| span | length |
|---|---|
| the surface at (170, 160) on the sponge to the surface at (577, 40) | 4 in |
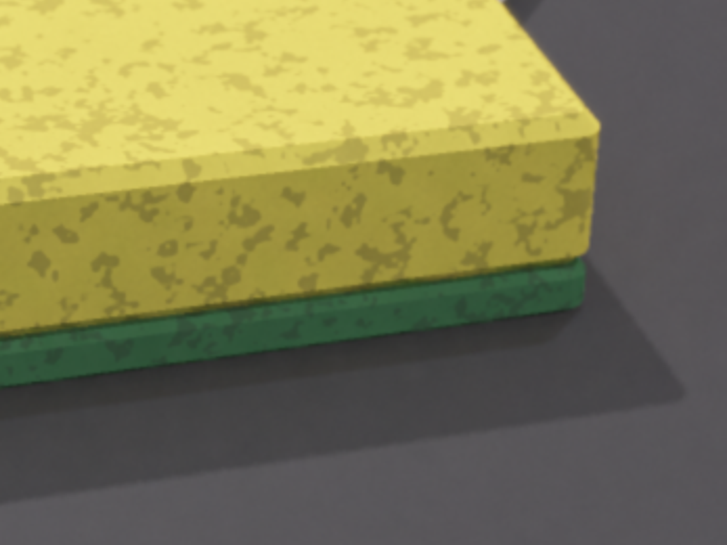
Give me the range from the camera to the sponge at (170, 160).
Approx. 12 in
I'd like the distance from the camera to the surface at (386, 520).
Approx. 11 in
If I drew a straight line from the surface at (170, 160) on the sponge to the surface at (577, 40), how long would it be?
4 in
